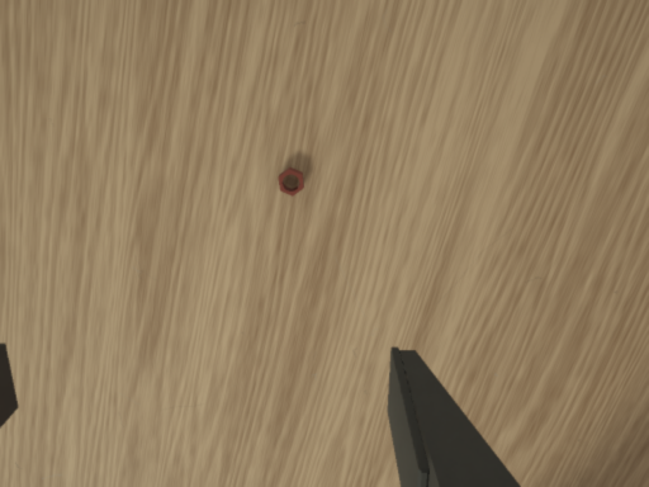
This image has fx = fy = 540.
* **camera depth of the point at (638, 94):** 20.8 centimetres
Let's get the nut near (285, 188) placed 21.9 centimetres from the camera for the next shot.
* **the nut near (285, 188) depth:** 21.7 centimetres
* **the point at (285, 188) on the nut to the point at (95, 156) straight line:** 7.7 centimetres
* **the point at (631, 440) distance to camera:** 26.7 centimetres
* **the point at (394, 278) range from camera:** 23.5 centimetres
